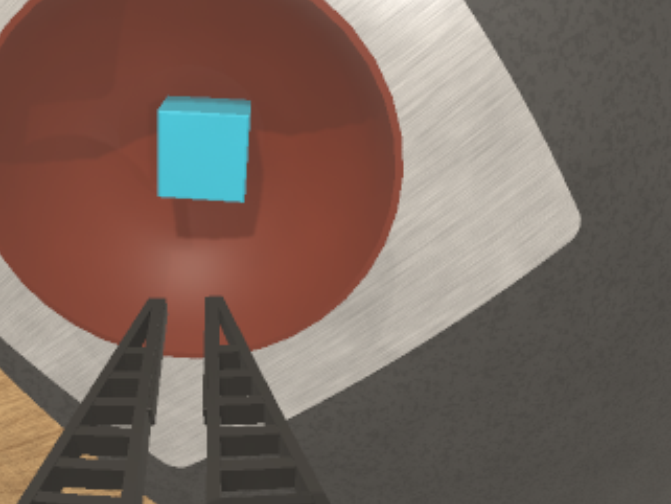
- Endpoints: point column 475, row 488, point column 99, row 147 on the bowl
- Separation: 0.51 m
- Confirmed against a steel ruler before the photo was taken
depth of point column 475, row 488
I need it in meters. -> 0.532
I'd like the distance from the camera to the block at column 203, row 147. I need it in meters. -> 0.256
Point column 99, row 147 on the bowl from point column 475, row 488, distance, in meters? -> 0.51
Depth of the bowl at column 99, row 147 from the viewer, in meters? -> 0.278
